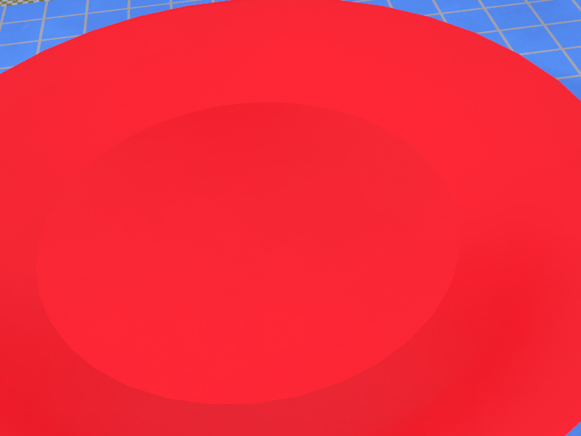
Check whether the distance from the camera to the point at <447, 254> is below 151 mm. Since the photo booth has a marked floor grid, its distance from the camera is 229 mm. no
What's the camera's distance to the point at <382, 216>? The depth is 242 mm.
